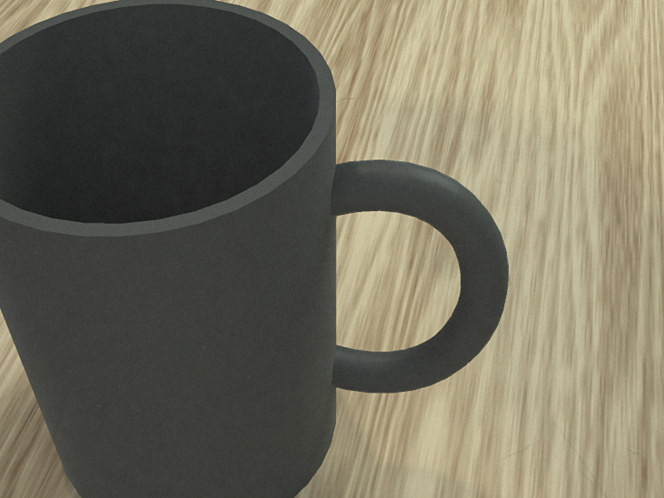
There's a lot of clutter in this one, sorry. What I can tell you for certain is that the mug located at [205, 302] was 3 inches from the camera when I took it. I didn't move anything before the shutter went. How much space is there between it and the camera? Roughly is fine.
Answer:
3 inches
